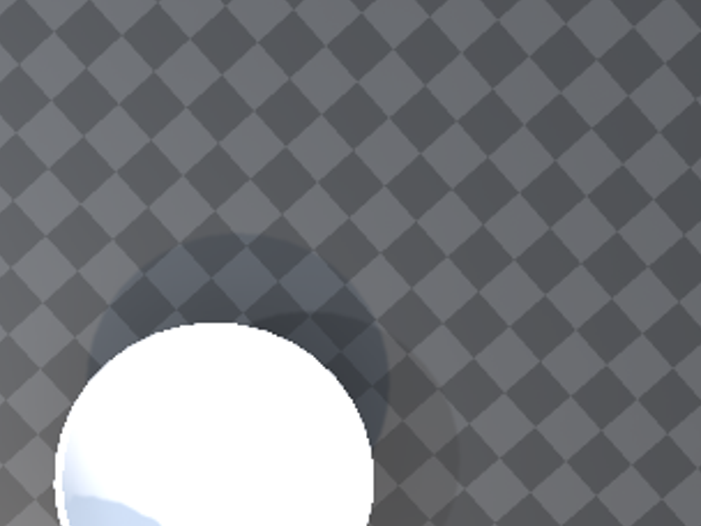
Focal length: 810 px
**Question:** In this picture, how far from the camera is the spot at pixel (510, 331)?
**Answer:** Somewhere near 36.4 cm.

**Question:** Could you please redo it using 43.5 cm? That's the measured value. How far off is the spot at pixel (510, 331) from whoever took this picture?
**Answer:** 43.5 cm.

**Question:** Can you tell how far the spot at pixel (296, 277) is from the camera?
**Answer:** The depth is 41.3 cm.

